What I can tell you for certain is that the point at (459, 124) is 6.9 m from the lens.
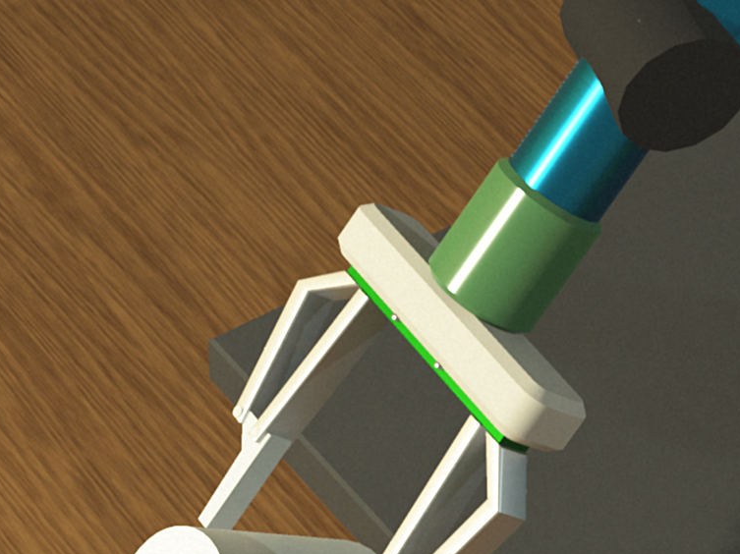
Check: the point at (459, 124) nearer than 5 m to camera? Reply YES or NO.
NO.
